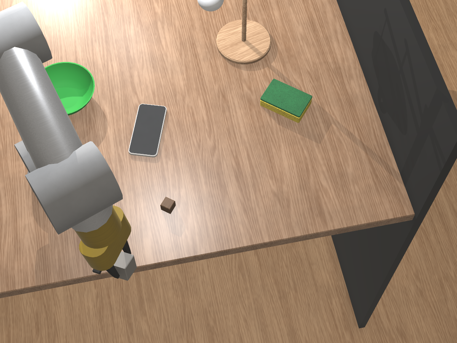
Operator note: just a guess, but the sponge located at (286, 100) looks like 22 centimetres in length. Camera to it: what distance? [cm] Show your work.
True size: about 11.4 cm
Edge pixels: (265, 90), (306, 110)
Size in pixels = sqrt((306 - 265)^2 + (110 - 90)^2) = 46 px
Focal length: about 710 px
Distance = focal length * true size / size in pixels = 710 * 11.4 / 46 = 176.0 cm
